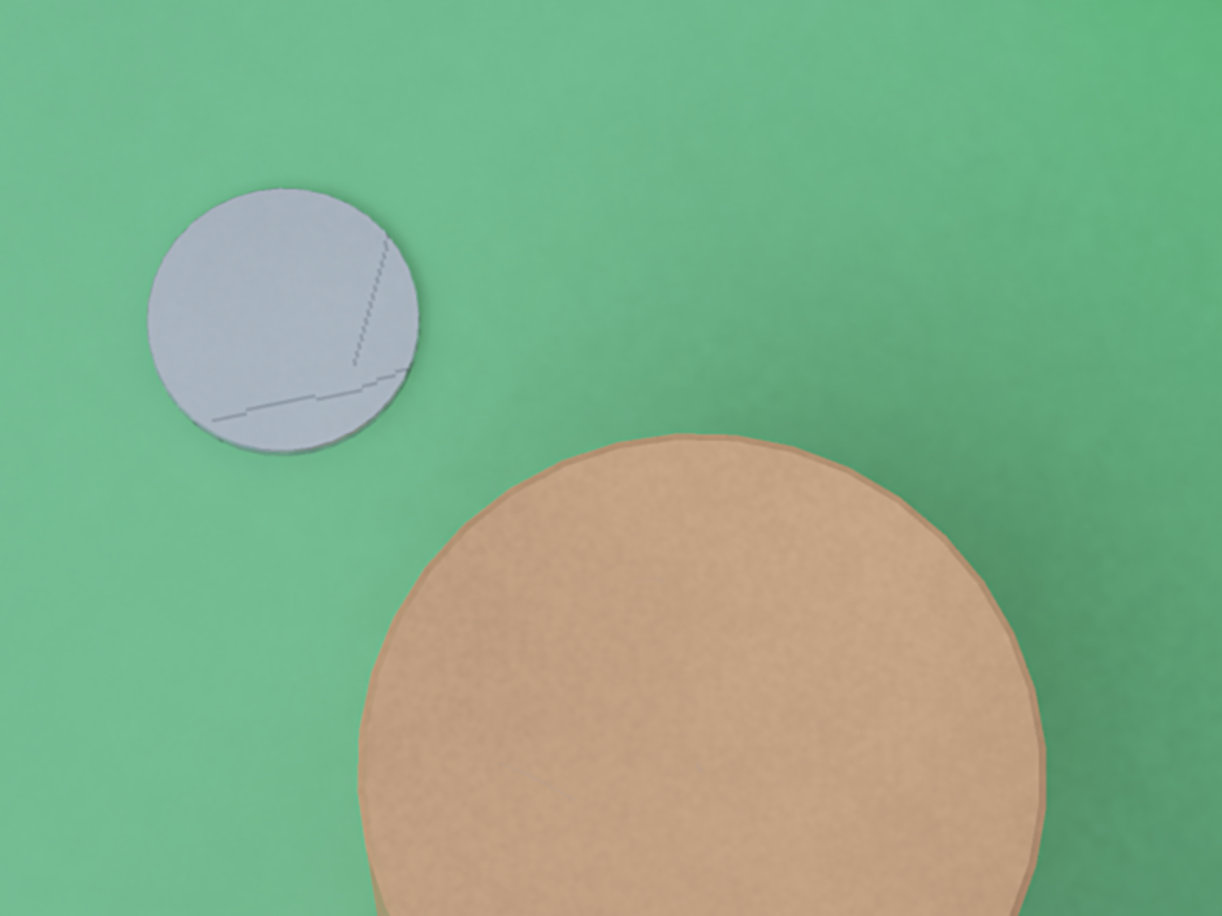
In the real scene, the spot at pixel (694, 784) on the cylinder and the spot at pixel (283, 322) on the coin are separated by 0.092 meters, point to point.
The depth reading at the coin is 0.347 meters.
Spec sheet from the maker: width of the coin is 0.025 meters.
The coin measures 0.025 meters across.
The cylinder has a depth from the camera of 0.271 meters.
